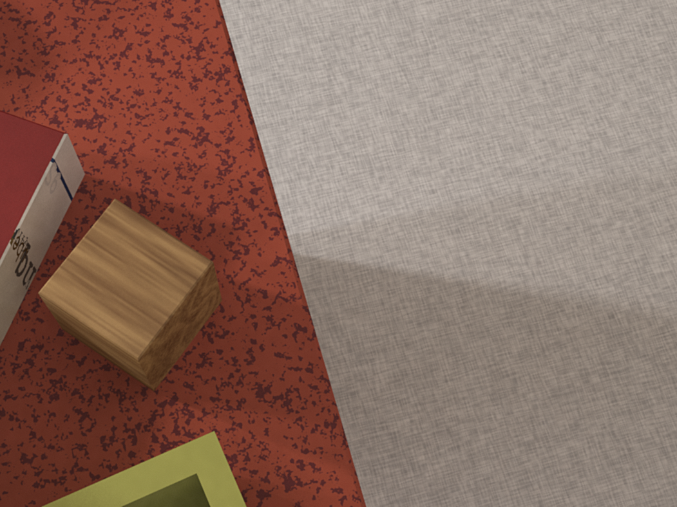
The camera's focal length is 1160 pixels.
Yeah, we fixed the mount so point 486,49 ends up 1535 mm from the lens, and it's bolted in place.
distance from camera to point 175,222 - 470 mm.
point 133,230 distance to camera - 421 mm.
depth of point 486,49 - 1535 mm.
